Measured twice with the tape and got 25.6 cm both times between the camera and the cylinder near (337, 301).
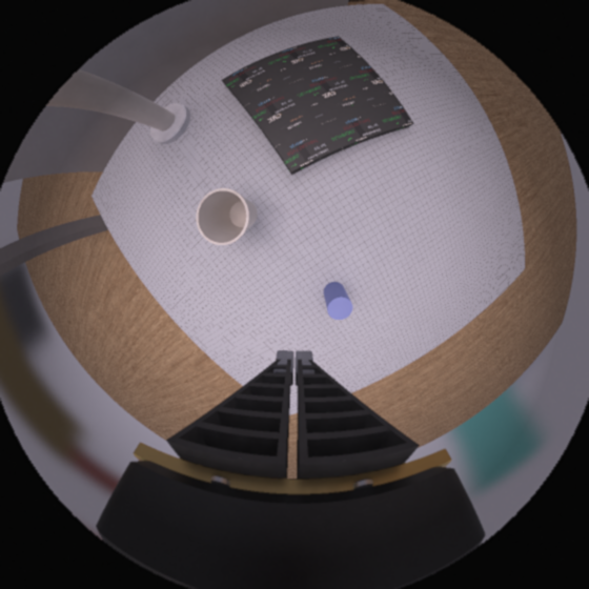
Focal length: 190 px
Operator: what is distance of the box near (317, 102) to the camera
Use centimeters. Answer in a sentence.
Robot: That's 17 cm.
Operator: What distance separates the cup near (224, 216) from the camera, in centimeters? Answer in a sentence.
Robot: It's 24.9 cm away.
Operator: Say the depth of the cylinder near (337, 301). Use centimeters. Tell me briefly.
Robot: From what you told me, 25.6 cm.
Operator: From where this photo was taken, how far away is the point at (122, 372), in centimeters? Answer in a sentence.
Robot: The depth is 144.3 cm.
